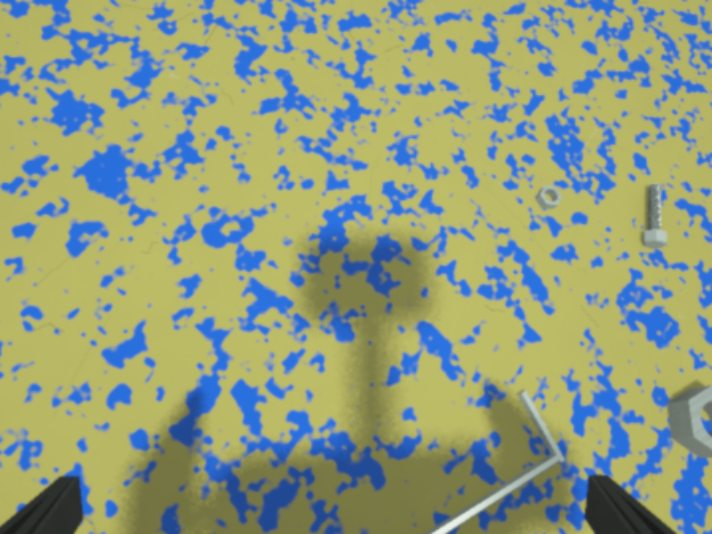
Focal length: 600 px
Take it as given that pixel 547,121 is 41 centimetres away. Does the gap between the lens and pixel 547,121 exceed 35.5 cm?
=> yes
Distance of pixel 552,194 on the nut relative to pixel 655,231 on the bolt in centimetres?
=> 6.8 cm
